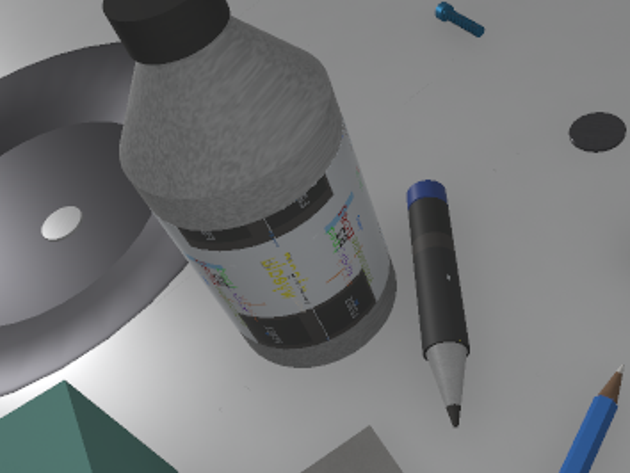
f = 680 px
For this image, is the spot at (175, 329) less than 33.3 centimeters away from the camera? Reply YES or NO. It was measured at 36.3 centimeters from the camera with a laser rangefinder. NO
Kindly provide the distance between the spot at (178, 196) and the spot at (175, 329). 14.3 centimeters
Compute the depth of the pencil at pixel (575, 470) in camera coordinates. 24.9 centimeters
